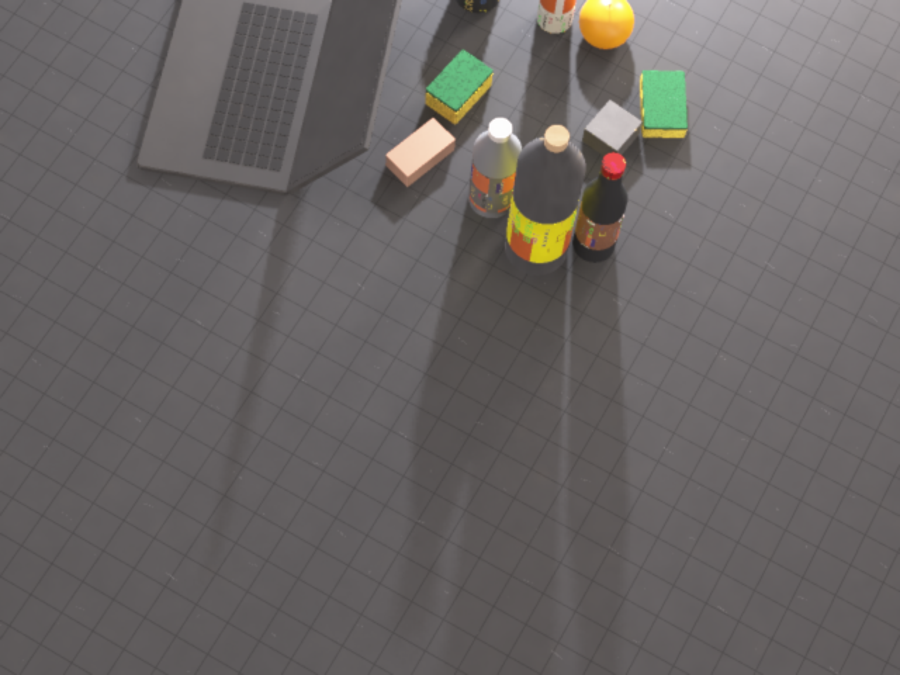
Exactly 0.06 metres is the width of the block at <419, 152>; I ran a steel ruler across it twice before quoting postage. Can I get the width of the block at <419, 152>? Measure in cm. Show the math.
Actual size = 6.0 cm, as given
No estimate is needed, so the answer is 6.0 cm.
